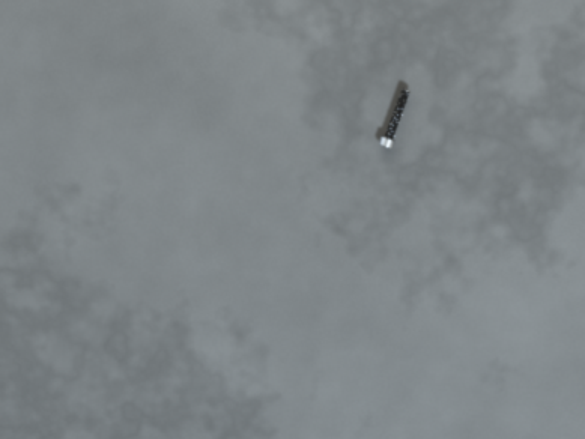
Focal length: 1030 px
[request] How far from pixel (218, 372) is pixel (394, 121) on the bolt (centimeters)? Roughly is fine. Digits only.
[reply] 13
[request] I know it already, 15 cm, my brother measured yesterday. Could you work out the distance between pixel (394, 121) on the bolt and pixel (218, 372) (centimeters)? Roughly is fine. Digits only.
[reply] 15
